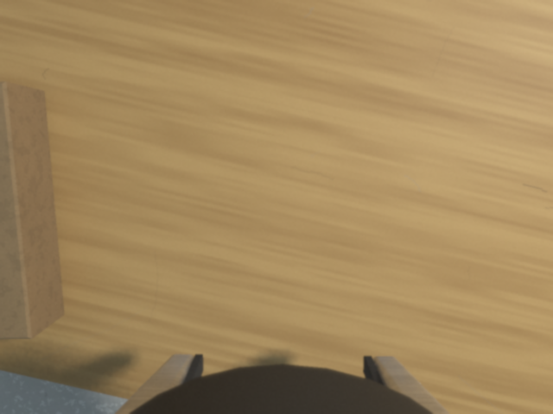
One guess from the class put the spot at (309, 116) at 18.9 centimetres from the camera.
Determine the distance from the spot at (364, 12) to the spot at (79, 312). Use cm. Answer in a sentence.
In the real scene, the spot at (364, 12) and the spot at (79, 312) are separated by 14.7 cm, point to point.
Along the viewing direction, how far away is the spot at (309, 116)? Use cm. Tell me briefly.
The spot at (309, 116) sits 14.8 cm from the camera.
